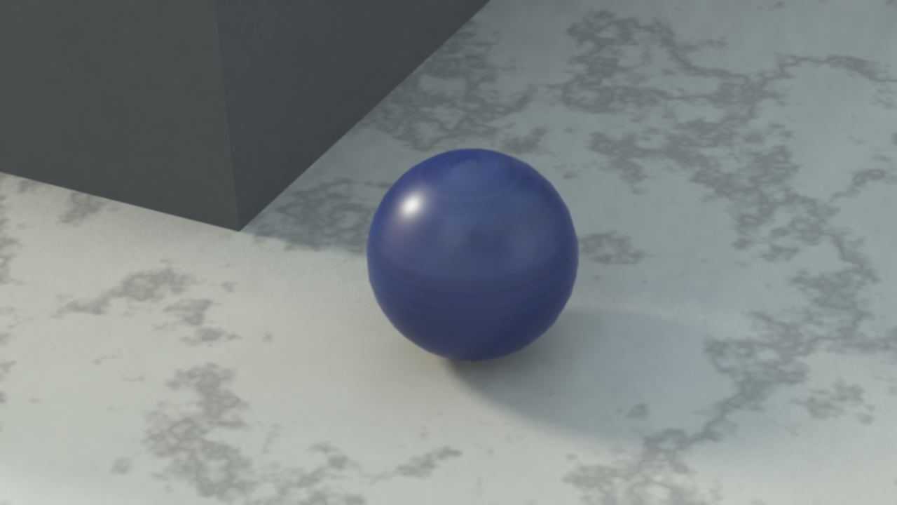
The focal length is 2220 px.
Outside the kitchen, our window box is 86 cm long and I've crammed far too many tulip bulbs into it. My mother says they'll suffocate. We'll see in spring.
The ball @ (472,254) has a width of 4 cm.
